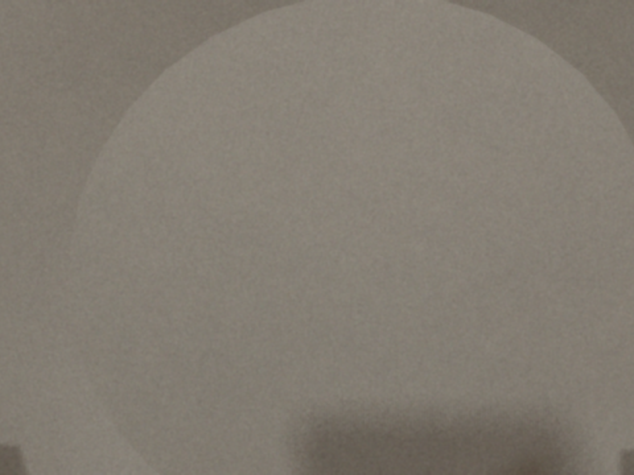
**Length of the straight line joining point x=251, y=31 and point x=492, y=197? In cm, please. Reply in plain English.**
My estimate is 4.7 cm.

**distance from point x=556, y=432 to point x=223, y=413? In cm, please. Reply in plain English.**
It comes to 6 cm.

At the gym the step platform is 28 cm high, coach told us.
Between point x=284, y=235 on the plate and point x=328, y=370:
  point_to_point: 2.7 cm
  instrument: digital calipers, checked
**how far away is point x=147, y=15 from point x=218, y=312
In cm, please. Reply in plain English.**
It comes to 5.2 cm.

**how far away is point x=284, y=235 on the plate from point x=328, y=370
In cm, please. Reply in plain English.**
You said it's 2.7 cm.

